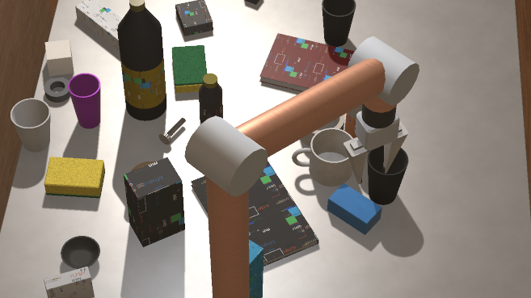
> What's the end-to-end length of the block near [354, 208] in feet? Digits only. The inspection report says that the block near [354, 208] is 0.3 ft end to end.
0.3
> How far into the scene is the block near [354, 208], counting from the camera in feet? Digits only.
6.9
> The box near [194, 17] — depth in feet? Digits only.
7.9
